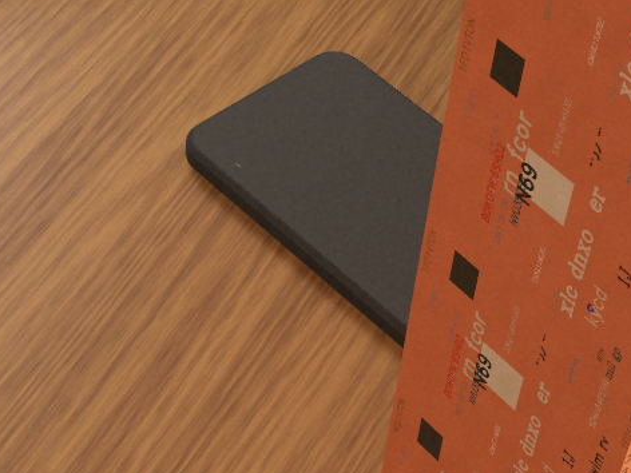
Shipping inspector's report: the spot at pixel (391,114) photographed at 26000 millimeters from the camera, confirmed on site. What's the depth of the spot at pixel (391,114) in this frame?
About 574 millimeters, going by the photo. Is 26000 millimeters a typo?
